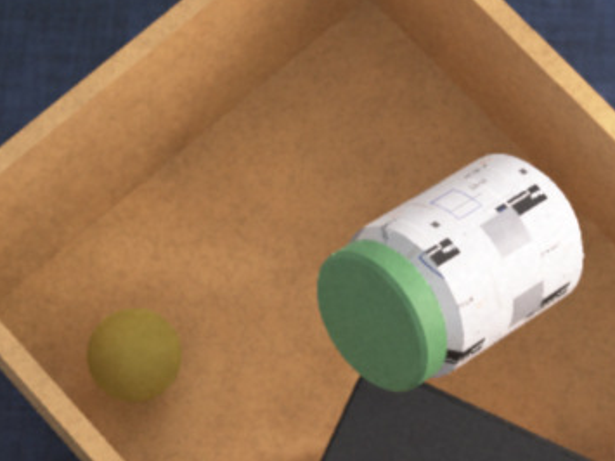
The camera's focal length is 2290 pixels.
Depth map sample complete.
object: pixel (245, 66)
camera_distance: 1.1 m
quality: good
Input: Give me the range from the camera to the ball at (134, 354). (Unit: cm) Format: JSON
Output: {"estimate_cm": 104.6}
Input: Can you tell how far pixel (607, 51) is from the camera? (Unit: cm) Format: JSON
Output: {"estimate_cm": 112.9}
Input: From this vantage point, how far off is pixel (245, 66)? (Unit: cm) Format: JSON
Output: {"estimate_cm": 110}
